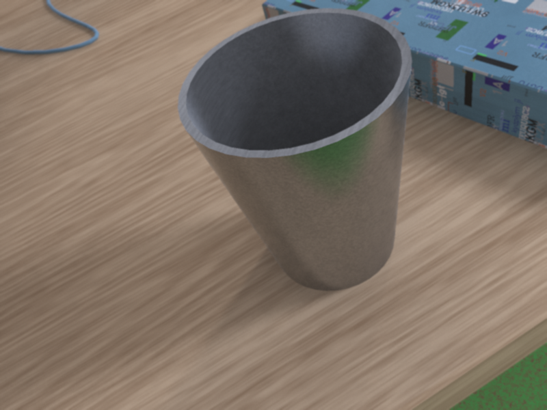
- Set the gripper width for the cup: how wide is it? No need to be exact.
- Just about 7 cm.
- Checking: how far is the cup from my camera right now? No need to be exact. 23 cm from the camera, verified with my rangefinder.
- You said it's 23 cm.
